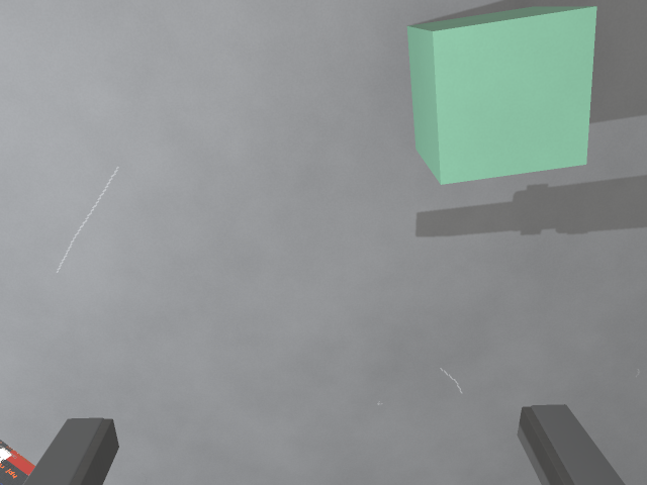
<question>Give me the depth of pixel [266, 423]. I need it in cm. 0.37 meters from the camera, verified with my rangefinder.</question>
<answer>37 centimeters</answer>
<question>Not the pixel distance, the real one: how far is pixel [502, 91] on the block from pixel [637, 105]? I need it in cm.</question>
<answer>11.6 centimeters</answer>
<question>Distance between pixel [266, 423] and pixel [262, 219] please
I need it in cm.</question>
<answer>15.5 centimeters</answer>
